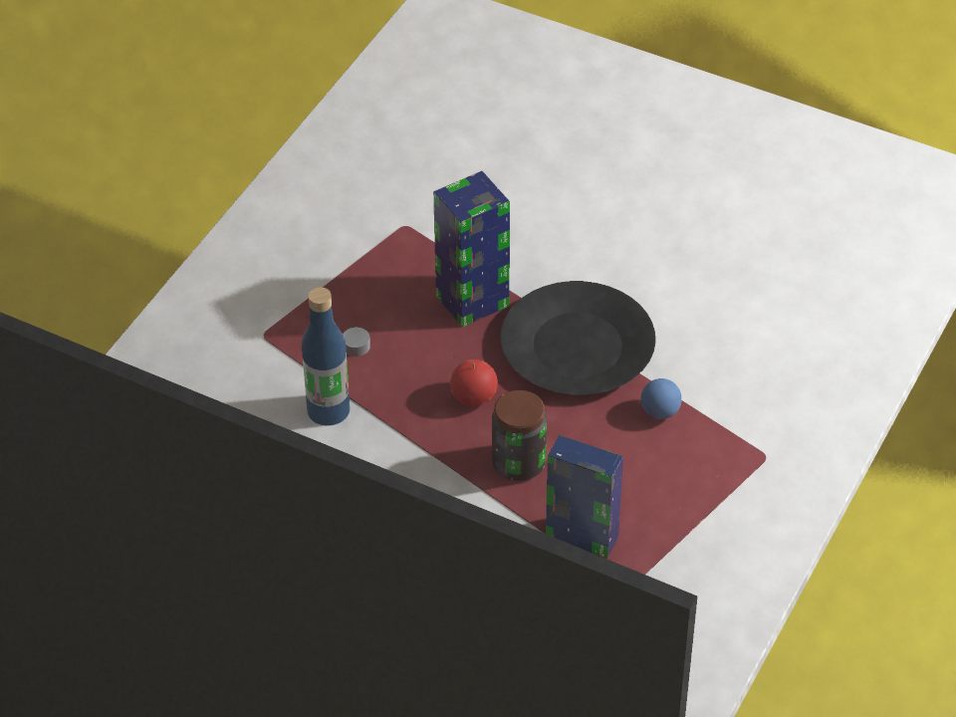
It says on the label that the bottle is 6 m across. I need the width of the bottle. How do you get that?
6 m can't be right, so I'll go by the picture.
Depth ≈ 329.7 cm
Opposite edges: (303, 357), (346, 354)
Size in pixels = √((346 − 303)² + (357 − 354)²) = 43 px
Focal length ≈ 2430 px
Real size = depth × size in pixels ÷ focal length = 329.7 × 43 ÷ 2430 = 5.8 cm
